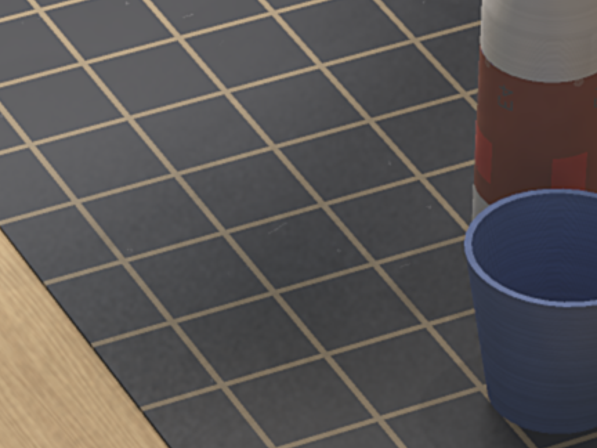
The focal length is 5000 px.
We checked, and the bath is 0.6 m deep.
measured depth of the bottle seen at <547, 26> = 2.2 m
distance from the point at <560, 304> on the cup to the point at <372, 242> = 0.2 m
